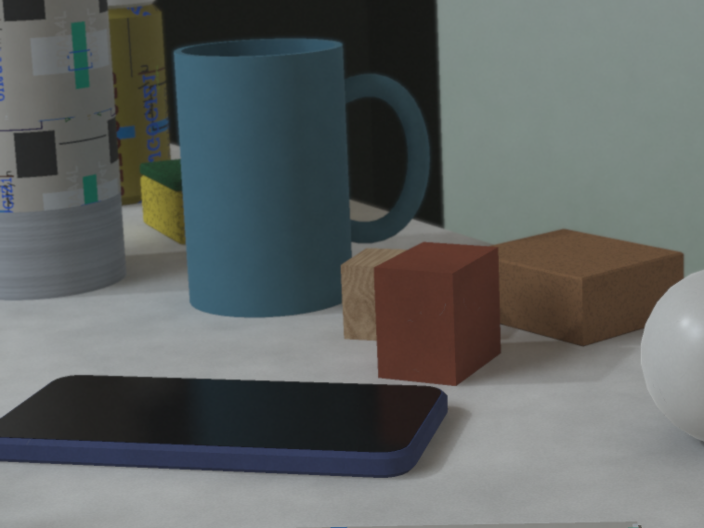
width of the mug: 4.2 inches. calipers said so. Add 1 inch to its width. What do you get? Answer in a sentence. It works out to 5.2 inches.
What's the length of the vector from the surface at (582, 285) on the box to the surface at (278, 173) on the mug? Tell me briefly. 5.4 inches
